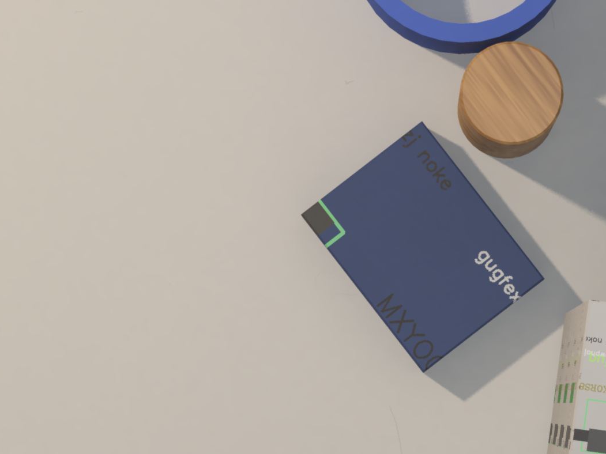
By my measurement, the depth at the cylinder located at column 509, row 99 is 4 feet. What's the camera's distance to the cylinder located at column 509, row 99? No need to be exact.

4 feet

